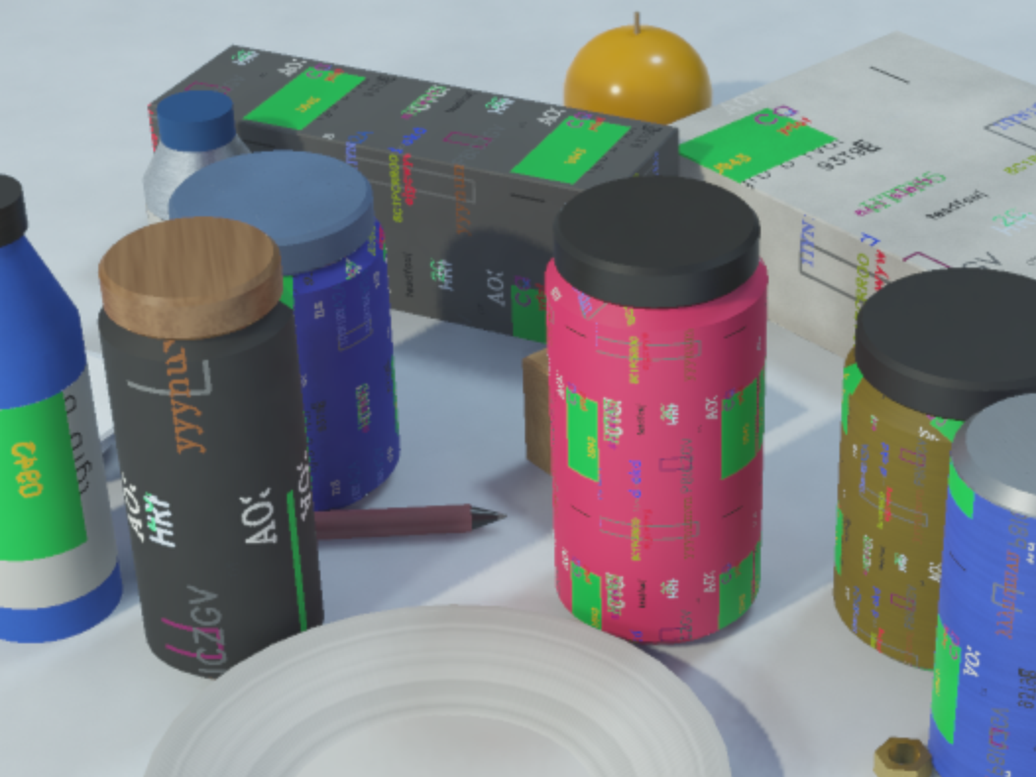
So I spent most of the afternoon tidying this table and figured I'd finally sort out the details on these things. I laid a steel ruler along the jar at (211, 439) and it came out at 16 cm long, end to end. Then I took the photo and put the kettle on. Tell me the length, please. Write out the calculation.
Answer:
Actual span = 16.0 cm (as stated)
Answer: 16.0 cm
